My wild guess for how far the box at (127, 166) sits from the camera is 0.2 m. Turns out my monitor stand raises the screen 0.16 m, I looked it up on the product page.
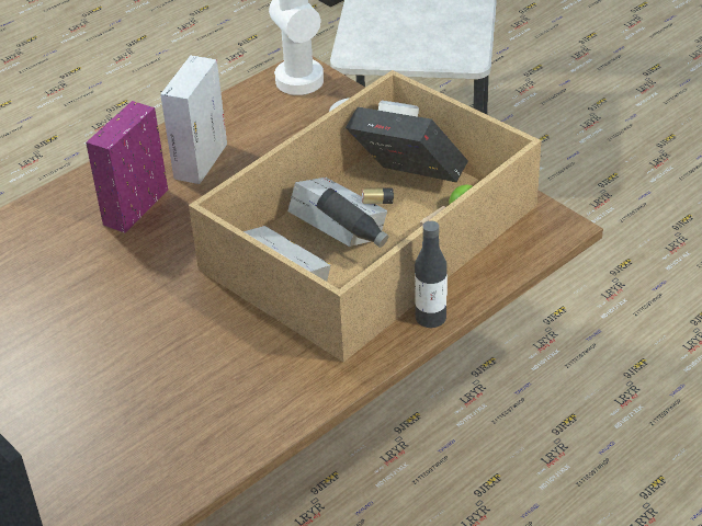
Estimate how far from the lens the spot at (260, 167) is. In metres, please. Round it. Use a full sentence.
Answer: The distance from the camera to the spot at (260, 167) is 2.8 m.
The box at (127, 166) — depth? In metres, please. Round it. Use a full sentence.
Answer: In camera coordinates, the box at (127, 166) has a depth of 2.8 m.
